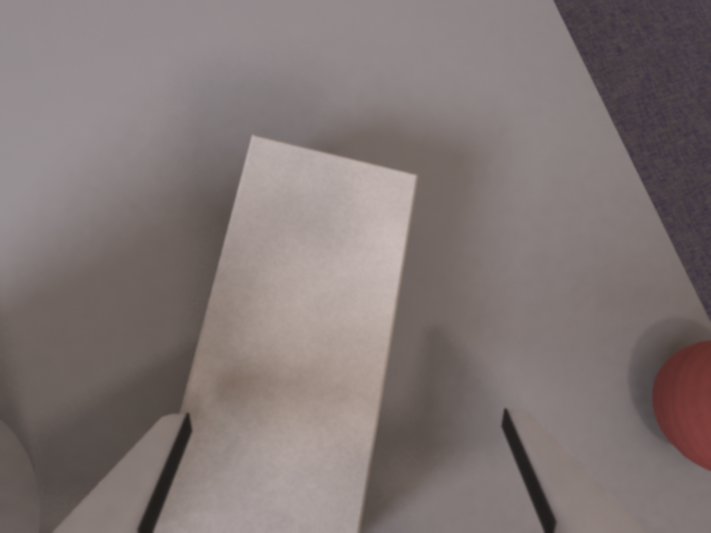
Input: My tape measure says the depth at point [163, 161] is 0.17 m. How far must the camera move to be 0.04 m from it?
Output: That comes to 0.13 m.
